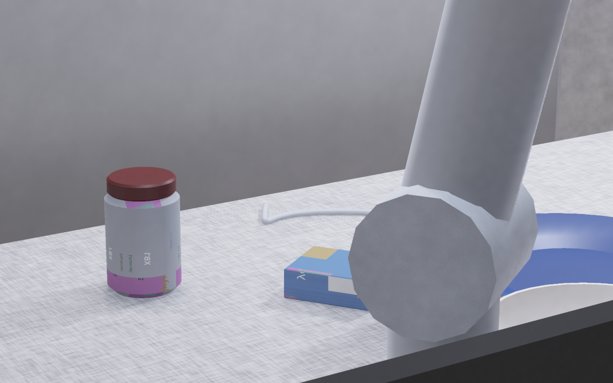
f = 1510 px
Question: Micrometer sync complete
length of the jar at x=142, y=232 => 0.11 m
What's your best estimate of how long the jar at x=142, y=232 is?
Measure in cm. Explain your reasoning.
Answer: Actual size ≈ 11.0 cm (your figure)
Answer: 11.0 cm
